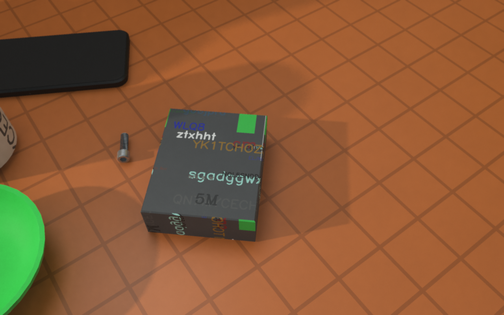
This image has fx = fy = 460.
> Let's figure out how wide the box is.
The span of the box from edge to edge is 7.2 centimeters.
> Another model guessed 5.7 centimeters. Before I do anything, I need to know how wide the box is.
The width across the box works out to 7.2 centimeters.
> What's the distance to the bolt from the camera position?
The camera is separated from the bolt by 33.7 centimeters.
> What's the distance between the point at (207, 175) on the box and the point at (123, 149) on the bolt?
In the real scene, the point at (207, 175) on the box and the point at (123, 149) on the bolt are separated by 7.7 centimeters, point to point.
